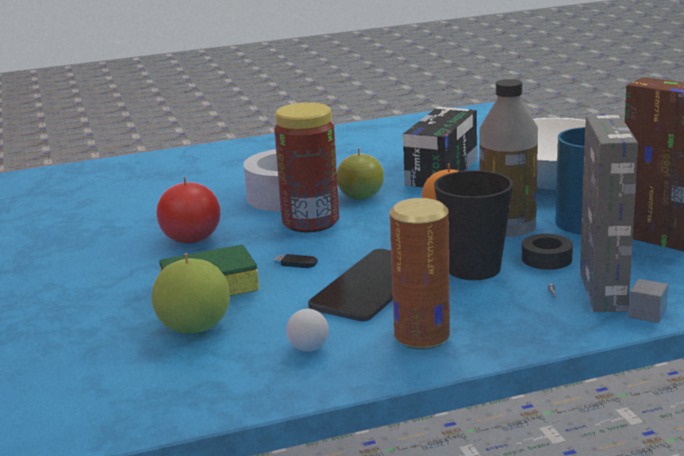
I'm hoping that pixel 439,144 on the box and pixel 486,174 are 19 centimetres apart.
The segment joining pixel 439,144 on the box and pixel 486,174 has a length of 22 centimetres.
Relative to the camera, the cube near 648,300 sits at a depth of 98 centimetres.
